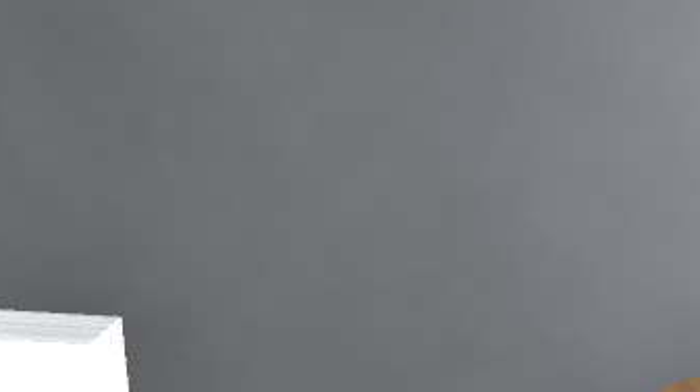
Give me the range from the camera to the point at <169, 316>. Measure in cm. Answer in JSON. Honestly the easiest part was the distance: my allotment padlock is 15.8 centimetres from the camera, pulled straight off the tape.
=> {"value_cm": 29.7}
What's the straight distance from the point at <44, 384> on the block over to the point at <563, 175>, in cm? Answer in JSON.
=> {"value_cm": 19.7}
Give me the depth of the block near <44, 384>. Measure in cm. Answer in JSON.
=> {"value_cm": 28.5}
